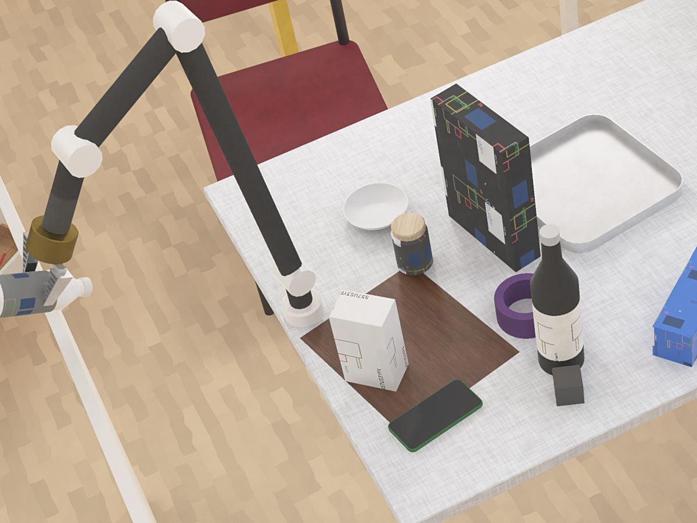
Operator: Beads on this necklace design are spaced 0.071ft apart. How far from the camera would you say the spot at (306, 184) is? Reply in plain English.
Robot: In camera coordinates, the spot at (306, 184) has a depth of 9ft.
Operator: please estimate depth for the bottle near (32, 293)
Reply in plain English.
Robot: The bottle near (32, 293) sits 7ft from the camera.
